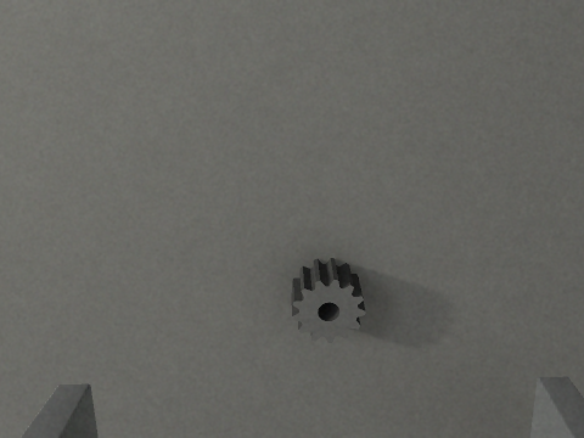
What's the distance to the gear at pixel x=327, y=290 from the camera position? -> 0.229 m
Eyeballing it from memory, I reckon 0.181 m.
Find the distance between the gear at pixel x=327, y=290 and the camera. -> 0.229 m
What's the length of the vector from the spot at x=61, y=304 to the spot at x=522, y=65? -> 0.186 m
